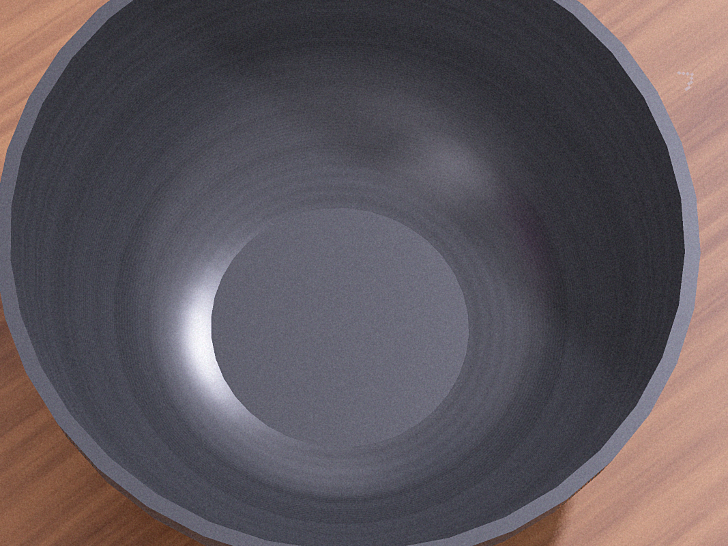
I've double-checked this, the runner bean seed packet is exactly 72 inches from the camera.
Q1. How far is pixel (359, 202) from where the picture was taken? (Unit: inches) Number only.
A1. 27

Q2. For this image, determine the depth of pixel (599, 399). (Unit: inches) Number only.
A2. 26

